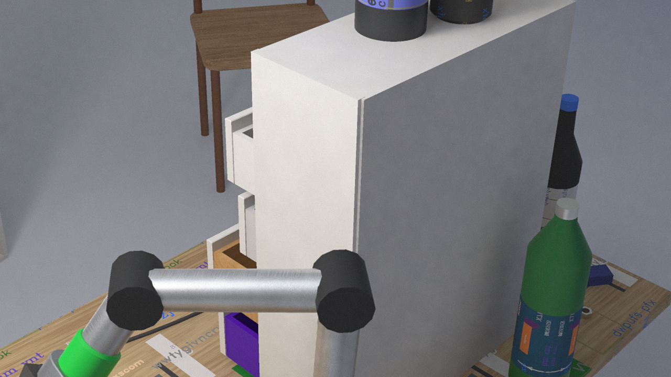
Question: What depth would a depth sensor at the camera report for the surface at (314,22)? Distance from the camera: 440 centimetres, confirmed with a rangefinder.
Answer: 440 centimetres

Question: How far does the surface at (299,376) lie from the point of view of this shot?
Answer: 182.3 centimetres

